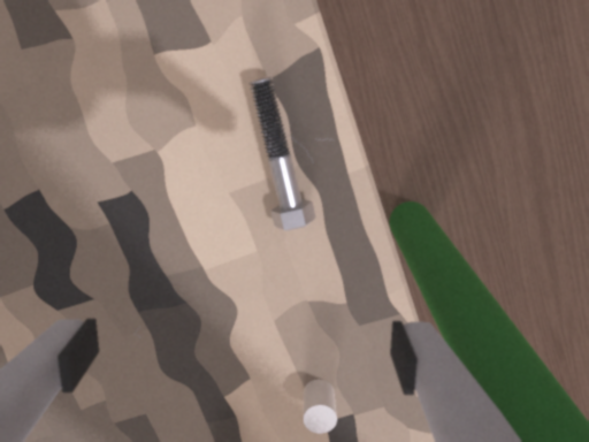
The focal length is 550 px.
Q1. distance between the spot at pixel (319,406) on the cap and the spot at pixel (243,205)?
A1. 9.6 cm

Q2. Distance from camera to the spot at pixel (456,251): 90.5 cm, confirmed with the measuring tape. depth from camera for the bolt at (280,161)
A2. 21.8 cm

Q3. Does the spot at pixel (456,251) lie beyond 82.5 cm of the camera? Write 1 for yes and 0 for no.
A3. 1

